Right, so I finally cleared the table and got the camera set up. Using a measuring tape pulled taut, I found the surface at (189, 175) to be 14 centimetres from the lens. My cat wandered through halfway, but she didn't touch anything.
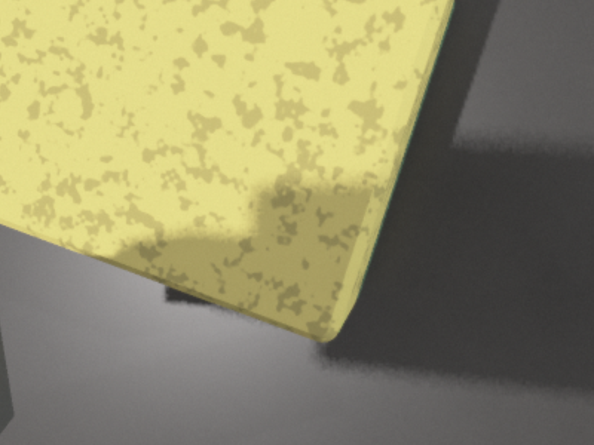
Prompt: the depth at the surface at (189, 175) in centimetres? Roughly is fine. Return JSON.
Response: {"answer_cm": 14}

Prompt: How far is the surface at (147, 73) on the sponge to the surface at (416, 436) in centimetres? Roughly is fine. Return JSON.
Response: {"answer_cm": 10}

